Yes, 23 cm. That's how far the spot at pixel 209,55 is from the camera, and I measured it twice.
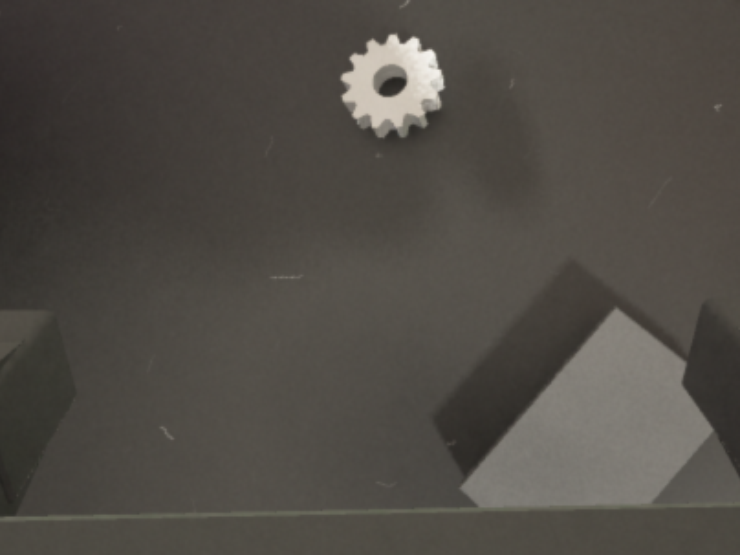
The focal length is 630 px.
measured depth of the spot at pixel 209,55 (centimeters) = 23
